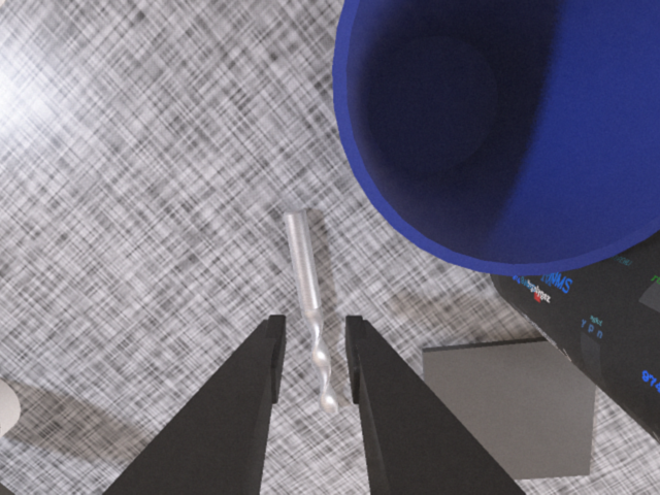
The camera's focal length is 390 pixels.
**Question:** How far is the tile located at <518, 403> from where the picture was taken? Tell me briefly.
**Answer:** Estimated at 22 cm.

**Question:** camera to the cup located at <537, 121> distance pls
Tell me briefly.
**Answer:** It's roughly 15 cm from the lens.

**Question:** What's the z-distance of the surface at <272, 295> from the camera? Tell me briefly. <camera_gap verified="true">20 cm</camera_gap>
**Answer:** The answer is 20 cm.

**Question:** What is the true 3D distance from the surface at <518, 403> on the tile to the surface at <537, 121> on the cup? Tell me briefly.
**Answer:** I get 15 cm.

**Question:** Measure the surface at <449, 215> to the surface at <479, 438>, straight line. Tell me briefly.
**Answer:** Straight line: 16 cm.

